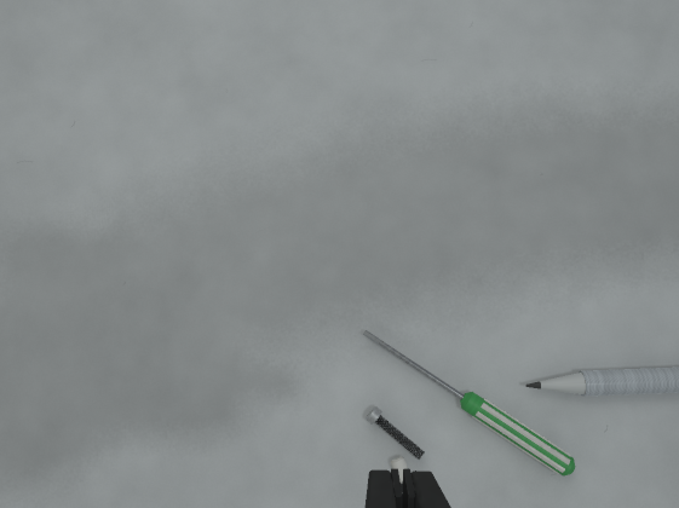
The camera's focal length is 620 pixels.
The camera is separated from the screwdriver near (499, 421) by 33.4 cm.
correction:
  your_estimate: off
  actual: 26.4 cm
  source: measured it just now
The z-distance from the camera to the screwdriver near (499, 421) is 26.4 cm.
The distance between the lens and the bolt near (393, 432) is 26.8 cm.
